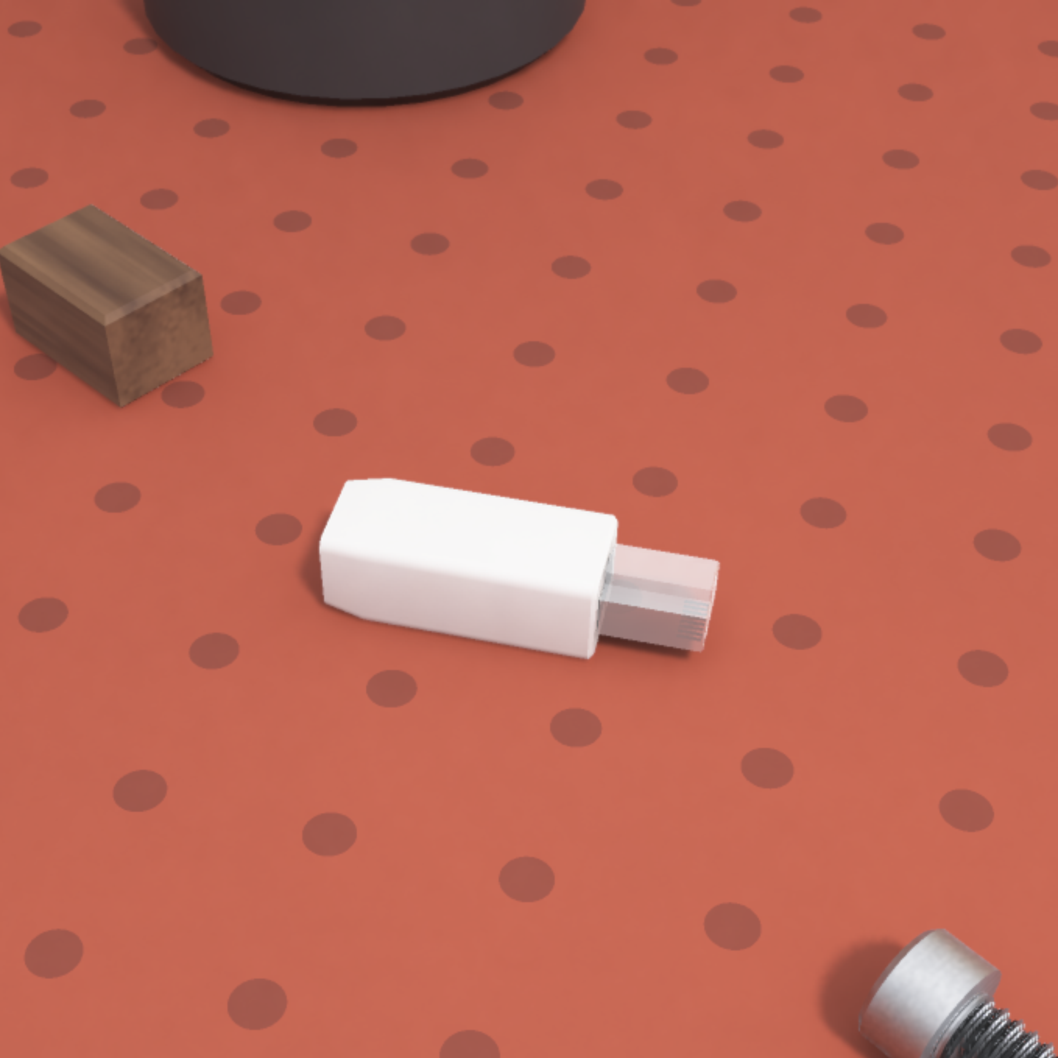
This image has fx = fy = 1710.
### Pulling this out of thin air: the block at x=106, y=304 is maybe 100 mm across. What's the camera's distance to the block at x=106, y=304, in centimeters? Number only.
26.6

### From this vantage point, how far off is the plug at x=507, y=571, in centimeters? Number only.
23.2

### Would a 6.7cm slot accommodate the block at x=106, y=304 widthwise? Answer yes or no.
yes

